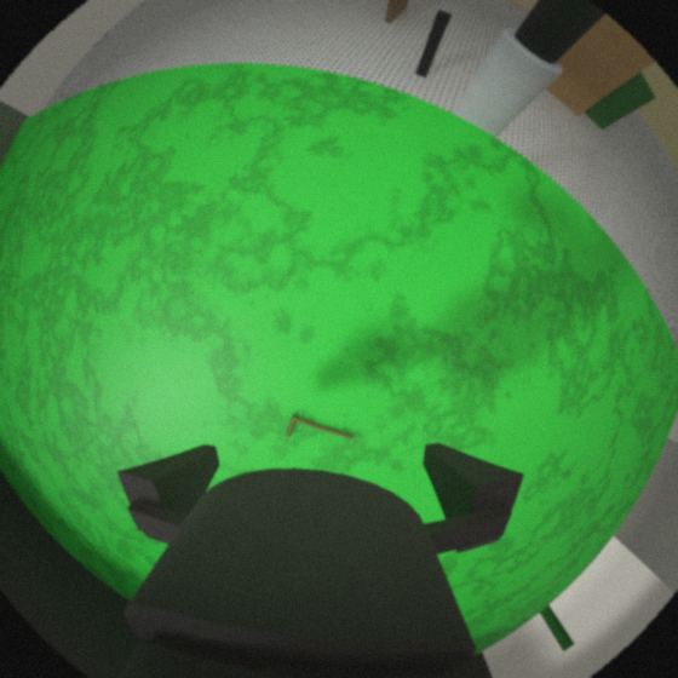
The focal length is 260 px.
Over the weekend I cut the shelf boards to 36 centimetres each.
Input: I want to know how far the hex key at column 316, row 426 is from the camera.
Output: Depth: 15.8 centimetres.
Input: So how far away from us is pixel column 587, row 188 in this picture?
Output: It's 92.4 centimetres away.
